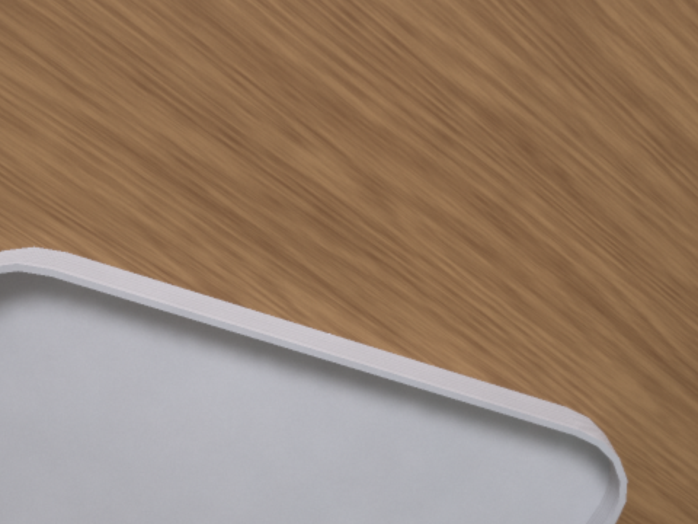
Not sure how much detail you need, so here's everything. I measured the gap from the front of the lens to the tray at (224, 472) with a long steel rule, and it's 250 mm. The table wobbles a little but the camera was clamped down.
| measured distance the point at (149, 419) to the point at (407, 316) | 98 mm |
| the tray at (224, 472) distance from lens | 250 mm |
